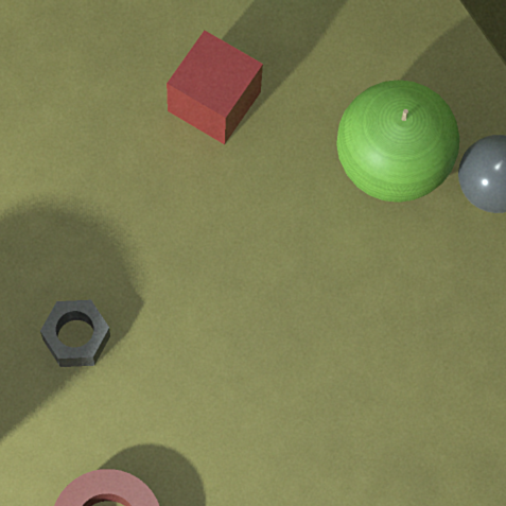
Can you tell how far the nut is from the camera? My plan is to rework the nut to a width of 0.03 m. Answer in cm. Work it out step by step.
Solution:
Actual size ≈ 3.6 cm
Endpoints: (41, 333), (109, 333)
Apparent size = 109 - 41 = 68 px
Focal length ≈ 1910 px
Distance from the camera = focal length · actual size / apparent size = 1910 · 3.6 / 68 = 101.1 cm
